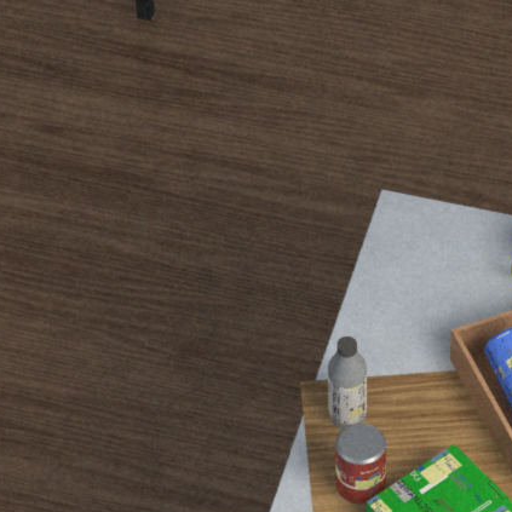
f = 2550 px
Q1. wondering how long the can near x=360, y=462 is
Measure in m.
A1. 0.12 meters.

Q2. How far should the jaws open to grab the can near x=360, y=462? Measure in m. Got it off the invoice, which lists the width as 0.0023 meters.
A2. I think there's been a mix-up: it looks like 0.07 meters, not 0.0023 meters.

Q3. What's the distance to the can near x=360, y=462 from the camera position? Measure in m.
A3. 3.71 meters.

